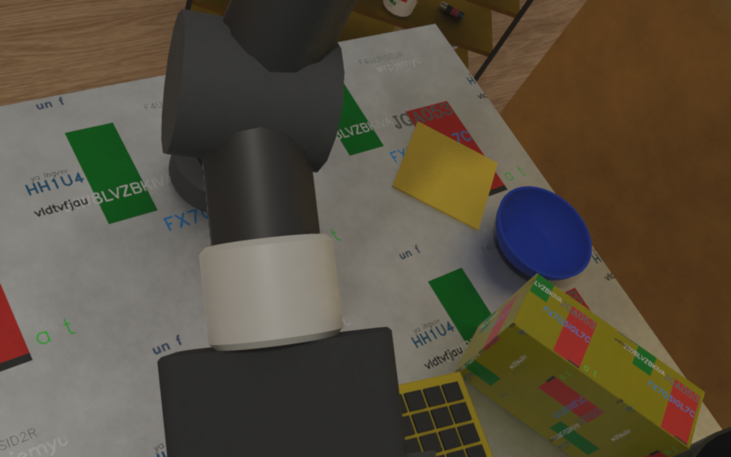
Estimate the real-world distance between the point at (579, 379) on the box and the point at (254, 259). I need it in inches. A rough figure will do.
15

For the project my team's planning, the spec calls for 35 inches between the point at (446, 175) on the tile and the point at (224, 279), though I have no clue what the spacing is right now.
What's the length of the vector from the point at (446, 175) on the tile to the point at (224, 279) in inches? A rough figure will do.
21

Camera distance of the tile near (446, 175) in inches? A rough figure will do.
34

